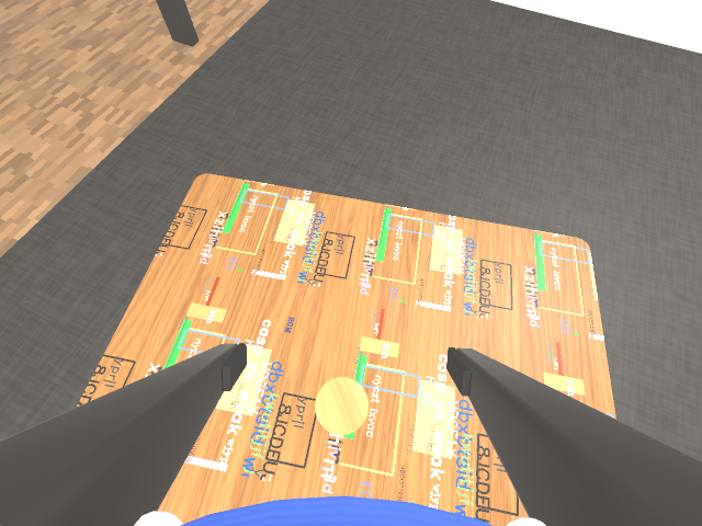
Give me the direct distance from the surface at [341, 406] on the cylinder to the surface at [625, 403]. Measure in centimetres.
A straight line from the surface at [341, 406] on the cylinder to the surface at [625, 403] would be 23.5 centimetres long.

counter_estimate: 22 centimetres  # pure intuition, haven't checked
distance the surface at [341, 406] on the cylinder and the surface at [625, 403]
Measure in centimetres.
A straight line from the surface at [341, 406] on the cylinder to the surface at [625, 403] would be 23.5 centimetres long.

